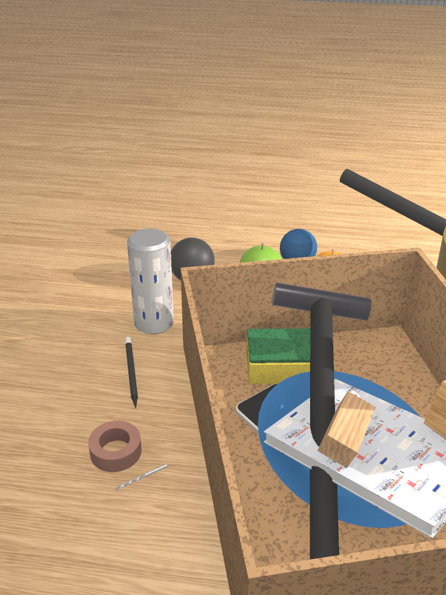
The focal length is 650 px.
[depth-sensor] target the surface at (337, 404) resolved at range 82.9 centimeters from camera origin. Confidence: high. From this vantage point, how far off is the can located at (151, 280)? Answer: Approximately 100.2 centimeters.
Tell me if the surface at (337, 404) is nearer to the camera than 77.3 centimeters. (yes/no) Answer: No.
